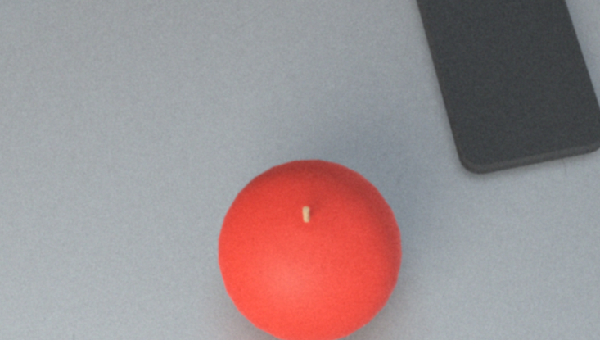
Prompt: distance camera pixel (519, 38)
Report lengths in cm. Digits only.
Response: 64.9

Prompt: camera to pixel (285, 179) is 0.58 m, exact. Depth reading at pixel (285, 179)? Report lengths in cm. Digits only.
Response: 58

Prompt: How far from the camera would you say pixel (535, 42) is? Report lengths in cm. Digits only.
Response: 67.2

